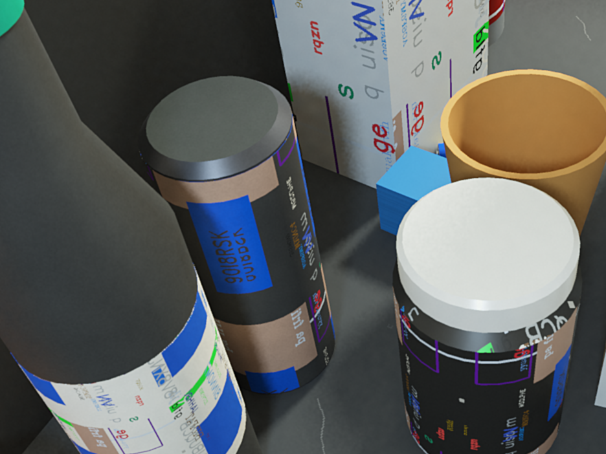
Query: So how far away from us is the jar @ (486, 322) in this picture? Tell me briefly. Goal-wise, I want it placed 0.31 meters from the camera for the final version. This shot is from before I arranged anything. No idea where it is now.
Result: 0.25 meters from the camera.
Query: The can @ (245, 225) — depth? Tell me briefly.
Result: Around 0.28 meters.
